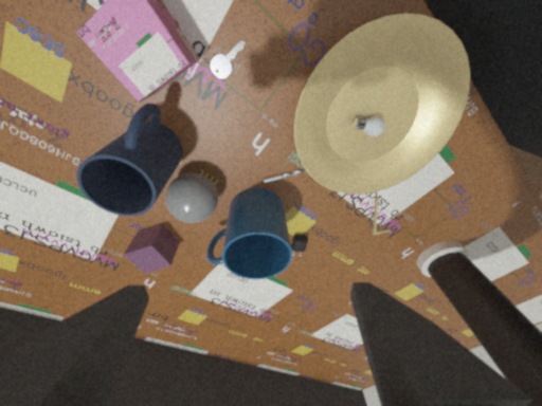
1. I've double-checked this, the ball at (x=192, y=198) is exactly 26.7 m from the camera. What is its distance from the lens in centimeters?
That 26.7 m doesn't fit this picture. I'd estimate 26.7 cm.
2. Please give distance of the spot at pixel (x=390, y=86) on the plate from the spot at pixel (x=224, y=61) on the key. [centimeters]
19 cm.
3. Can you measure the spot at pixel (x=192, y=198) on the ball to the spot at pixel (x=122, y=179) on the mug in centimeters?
8 cm.
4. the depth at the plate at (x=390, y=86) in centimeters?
26 cm.
